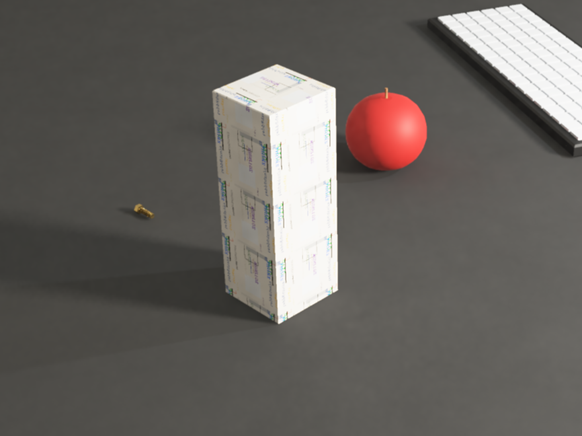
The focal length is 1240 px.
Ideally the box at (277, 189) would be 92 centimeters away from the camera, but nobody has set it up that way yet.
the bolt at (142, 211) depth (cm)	114
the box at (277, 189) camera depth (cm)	93
